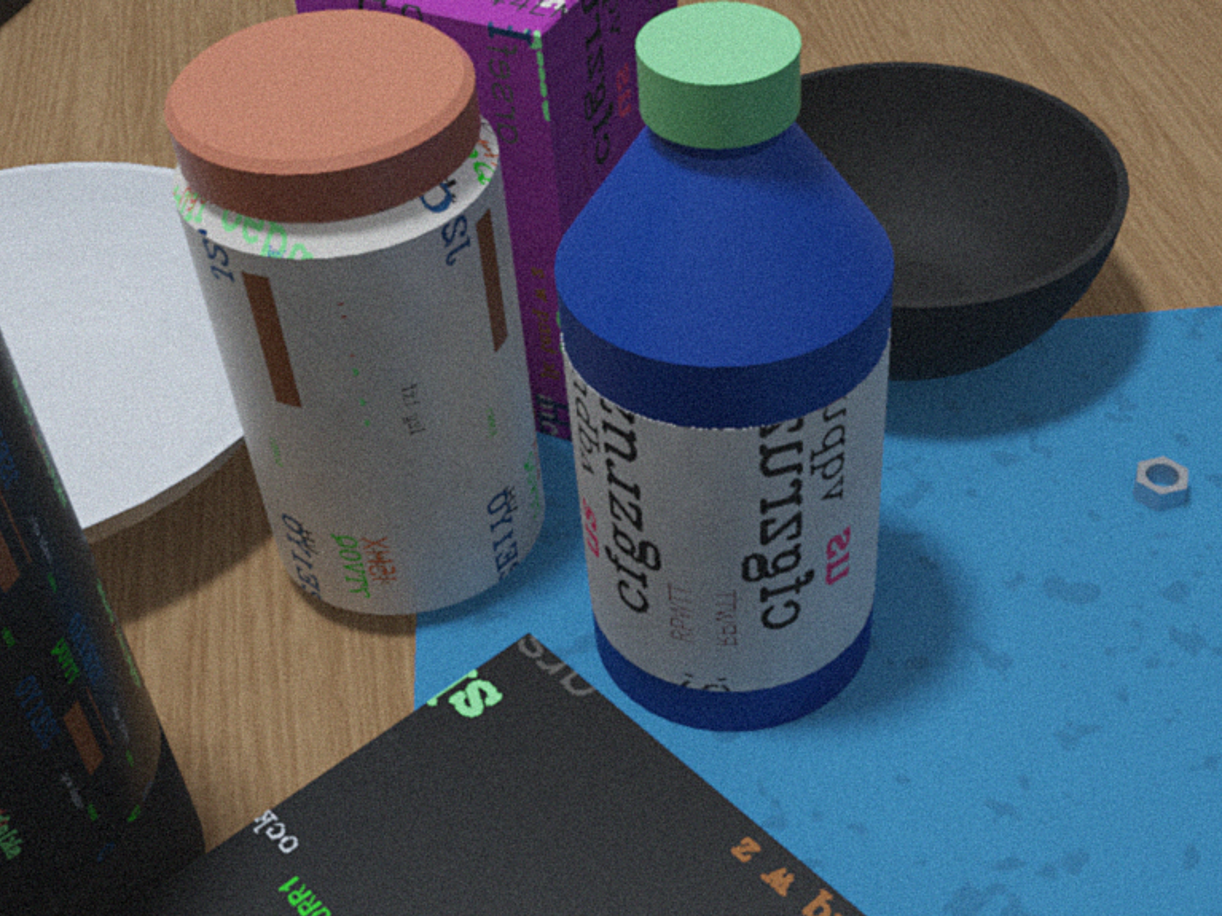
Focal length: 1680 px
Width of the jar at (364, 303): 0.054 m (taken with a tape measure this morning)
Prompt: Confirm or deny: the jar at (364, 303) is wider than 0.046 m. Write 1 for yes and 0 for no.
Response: 1

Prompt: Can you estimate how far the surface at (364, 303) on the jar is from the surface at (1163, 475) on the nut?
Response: 0.177 m

